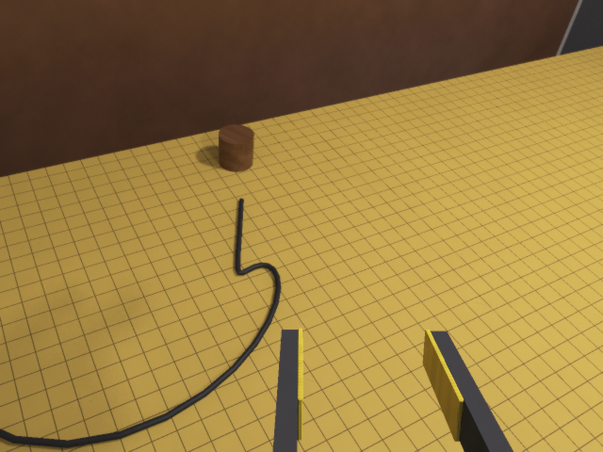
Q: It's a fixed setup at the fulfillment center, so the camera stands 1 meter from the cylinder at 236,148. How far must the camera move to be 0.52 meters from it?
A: 0.48 meters
